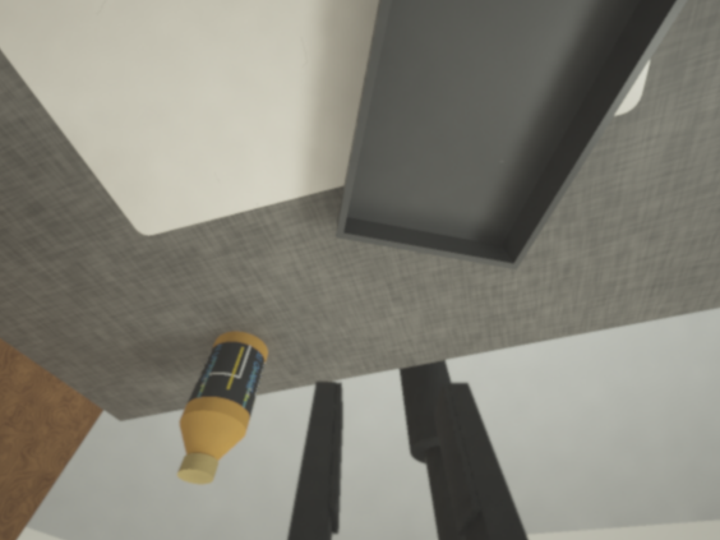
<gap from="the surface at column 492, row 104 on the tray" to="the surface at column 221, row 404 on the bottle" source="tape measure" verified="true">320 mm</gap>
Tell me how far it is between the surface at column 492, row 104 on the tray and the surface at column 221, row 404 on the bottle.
320 mm
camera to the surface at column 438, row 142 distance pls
235 mm
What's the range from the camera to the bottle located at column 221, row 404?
280 mm
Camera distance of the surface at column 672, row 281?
317 mm
